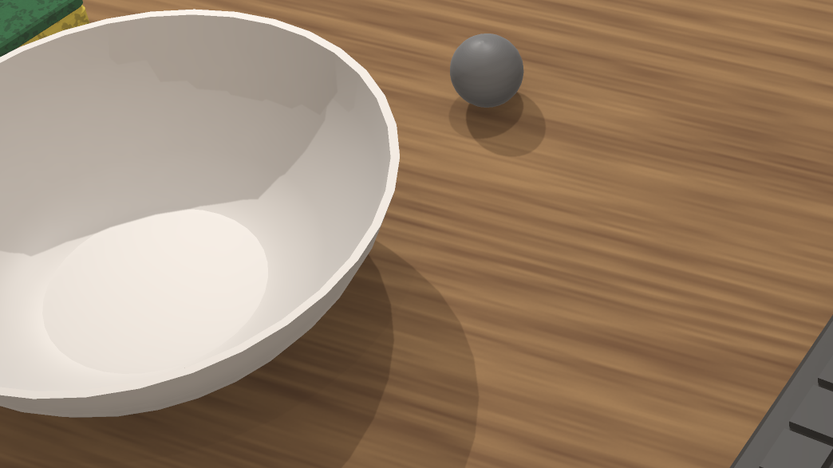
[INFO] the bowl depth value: 750 millimeters
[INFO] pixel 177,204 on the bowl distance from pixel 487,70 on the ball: 119 millimeters
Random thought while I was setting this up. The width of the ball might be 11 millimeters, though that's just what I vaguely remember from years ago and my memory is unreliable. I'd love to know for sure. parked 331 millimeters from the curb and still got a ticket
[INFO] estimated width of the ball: 26 millimeters
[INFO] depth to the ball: 757 millimeters
